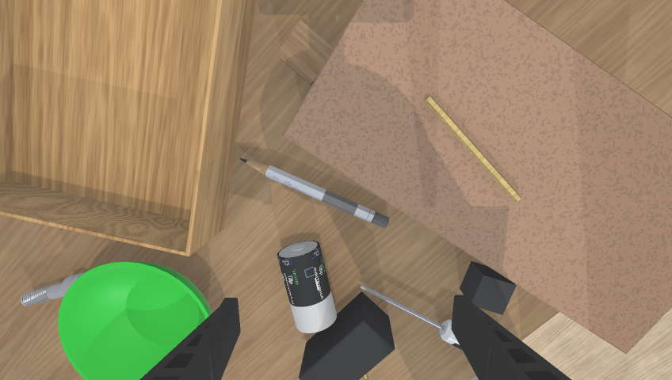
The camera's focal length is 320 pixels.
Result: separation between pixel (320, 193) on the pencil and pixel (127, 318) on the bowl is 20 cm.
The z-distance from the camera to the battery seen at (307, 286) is 23 cm.
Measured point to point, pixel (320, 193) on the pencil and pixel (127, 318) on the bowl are 20 cm apart.
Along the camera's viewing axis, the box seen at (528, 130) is 14.5 cm out.
